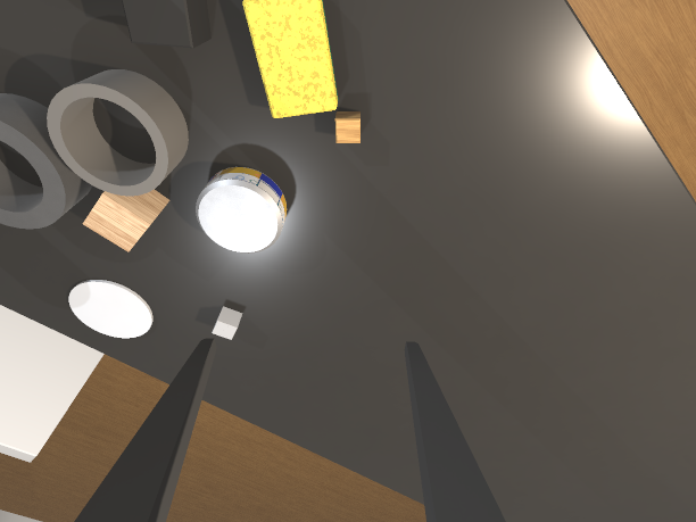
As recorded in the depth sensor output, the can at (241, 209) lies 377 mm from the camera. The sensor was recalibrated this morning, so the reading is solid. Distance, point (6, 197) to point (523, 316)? I get 581 mm.
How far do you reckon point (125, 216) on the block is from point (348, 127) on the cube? It comes to 225 mm.
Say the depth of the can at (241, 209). No need to estimate: it's 377 mm.
